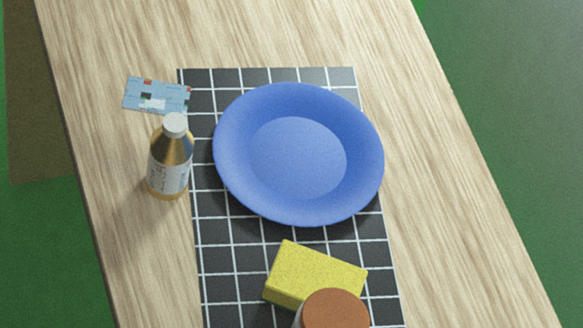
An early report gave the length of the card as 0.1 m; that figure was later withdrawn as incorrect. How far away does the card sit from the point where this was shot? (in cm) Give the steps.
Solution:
Actual size ≈ 8.5 cm
Edge pixels: (125, 91), (188, 102)
Size in pixels = sqrt((188 - 125)^2 + (102 - 91)^2) = 64 px
Focal length ≈ 1300 px
Distance from the camera = focal length * actual size / size in pixels = 1300 * 8.5 / 64 = 172.7 cm
